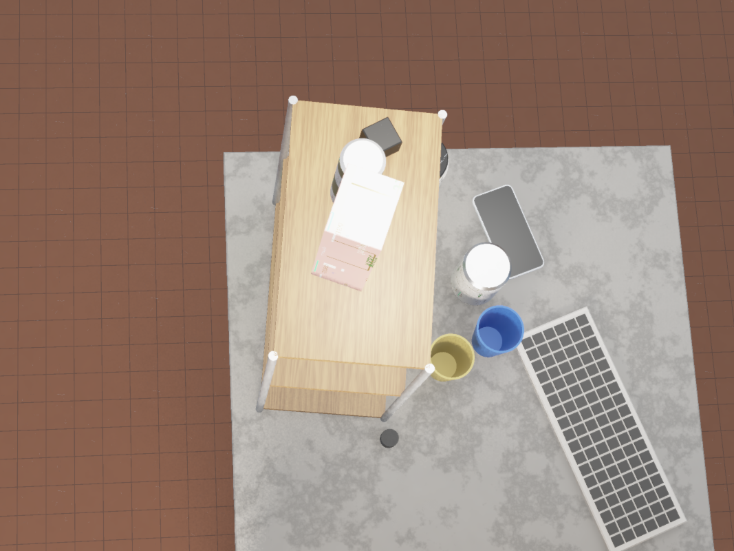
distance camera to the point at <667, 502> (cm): 210
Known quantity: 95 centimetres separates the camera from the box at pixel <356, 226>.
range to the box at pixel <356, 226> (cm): 95
